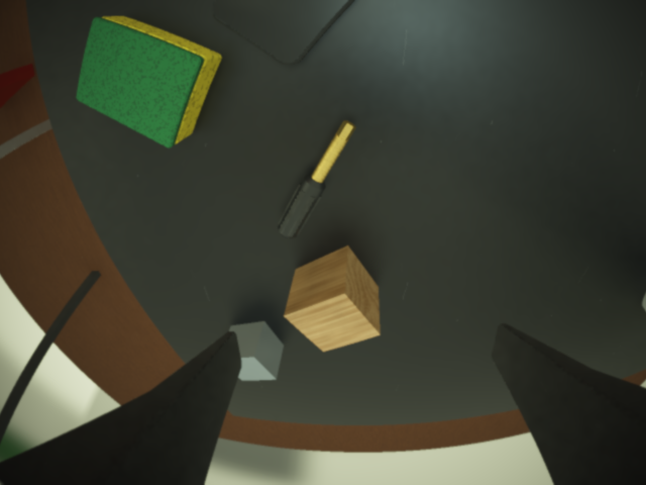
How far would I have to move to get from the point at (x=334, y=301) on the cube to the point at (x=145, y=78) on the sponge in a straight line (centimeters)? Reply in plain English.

18.9 centimeters or so.

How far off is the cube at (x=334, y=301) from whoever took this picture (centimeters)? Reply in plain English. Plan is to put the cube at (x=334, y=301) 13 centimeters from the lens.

Around 20 centimeters.

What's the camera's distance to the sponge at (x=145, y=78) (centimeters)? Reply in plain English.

14.1 centimeters or so.

